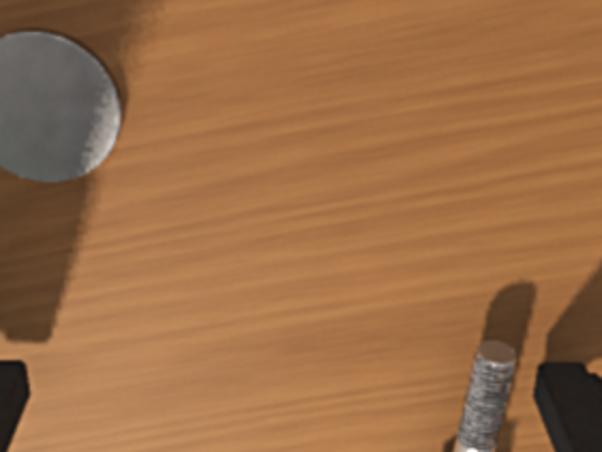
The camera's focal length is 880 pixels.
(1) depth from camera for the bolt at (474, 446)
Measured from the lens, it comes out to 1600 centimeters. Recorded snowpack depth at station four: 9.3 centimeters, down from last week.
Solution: I think there's been a mix-up: it looks like 13.2 centimeters, not 1600 centimeters.
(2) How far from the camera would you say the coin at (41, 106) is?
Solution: 11.2 centimeters
